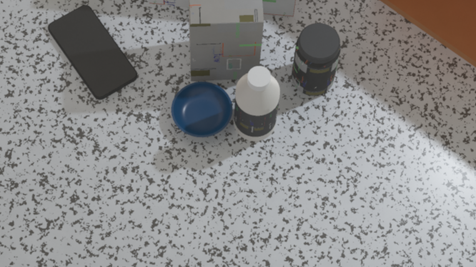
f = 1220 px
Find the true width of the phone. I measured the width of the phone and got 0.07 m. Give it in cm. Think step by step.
Physical size = 7.0 cm, as given
No estimate is needed, so the answer is 7.0 cm.
